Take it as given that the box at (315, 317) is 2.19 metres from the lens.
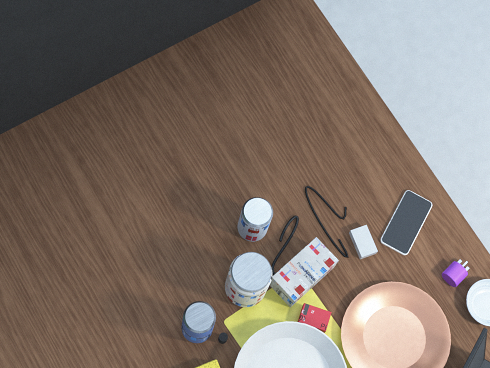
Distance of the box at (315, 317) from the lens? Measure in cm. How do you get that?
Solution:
Depth = 219.0 cm (from the question)
So the depth is 219.0 cm.
